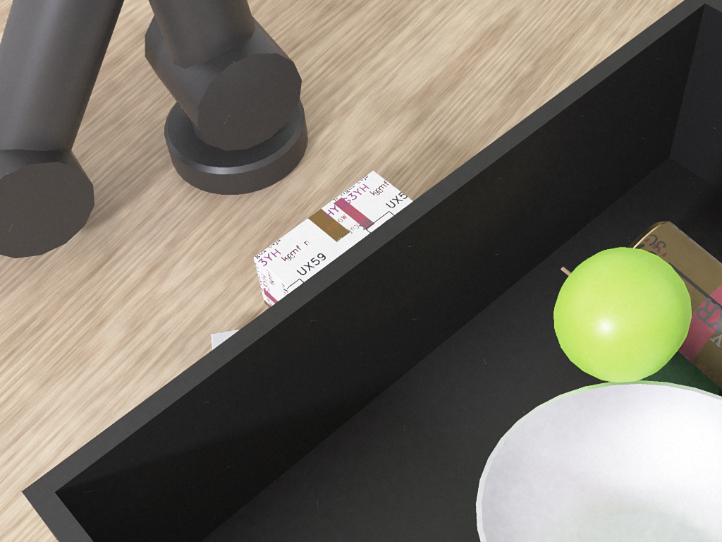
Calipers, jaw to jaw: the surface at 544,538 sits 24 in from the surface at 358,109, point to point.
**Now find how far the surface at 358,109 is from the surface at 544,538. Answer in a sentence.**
From the surface at 544,538 to the surface at 358,109 it is 24 in.

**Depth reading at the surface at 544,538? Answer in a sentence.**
The distance between the lens and the surface at 544,538 is 30 in.

